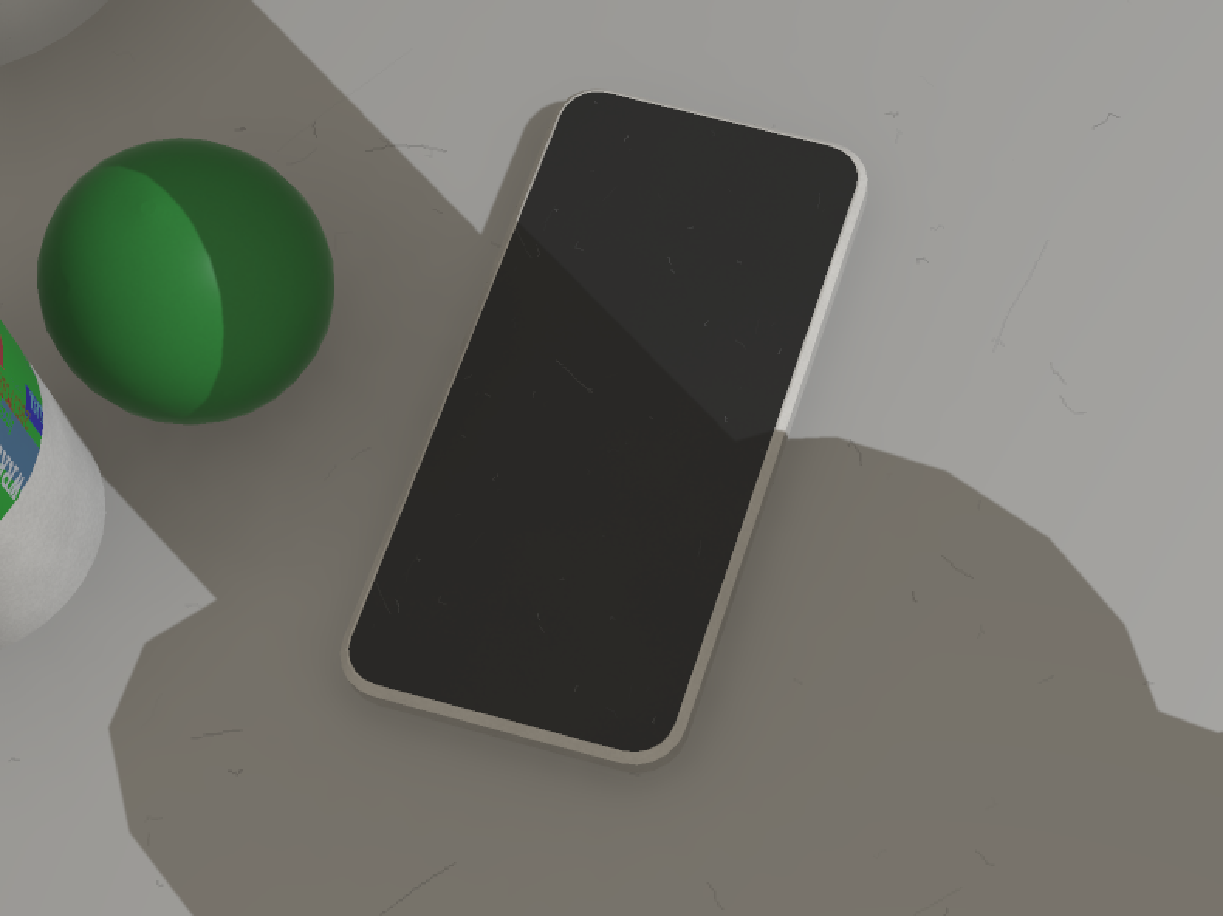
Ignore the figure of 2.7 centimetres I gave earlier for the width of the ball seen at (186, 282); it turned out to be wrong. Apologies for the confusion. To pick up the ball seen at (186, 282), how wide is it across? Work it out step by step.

Depth ≈ 48.1 cm
Endpoints: (37, 281), (333, 281)
Size in pixels = 333 − 37 = 296 px
Focal length ≈ 2480 px
Actual size = depth × size in pixels / focal length = 48.1 × 296 / 2480 = 5.7 cm
